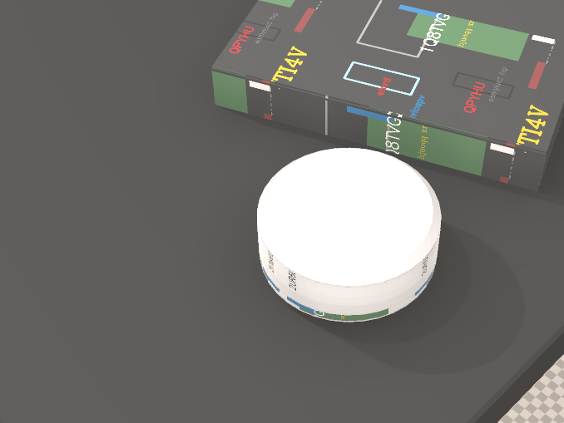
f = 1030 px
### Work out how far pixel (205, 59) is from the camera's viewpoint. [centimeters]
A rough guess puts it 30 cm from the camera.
Approximately 60.1 cm

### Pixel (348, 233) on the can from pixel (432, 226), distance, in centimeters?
Approximately 3.8 cm

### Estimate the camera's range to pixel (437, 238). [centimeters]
Approximately 46.9 cm

